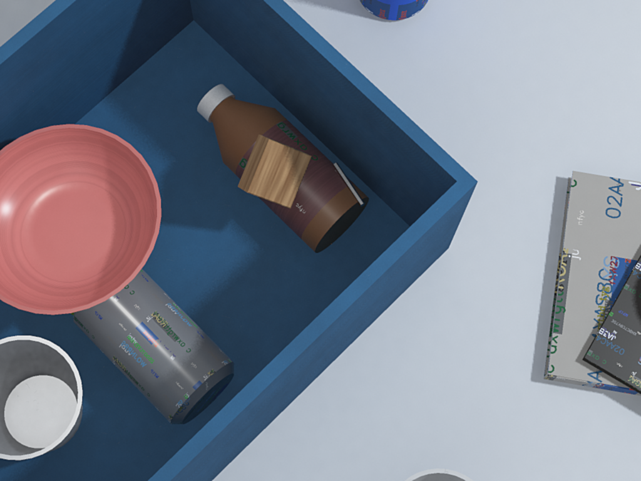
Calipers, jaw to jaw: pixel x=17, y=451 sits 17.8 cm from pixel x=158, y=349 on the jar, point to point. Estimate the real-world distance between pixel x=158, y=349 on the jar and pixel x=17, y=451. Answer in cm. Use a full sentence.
Taking depth into account, pixel x=158, y=349 on the jar and pixel x=17, y=451 are 17.8 cm apart.

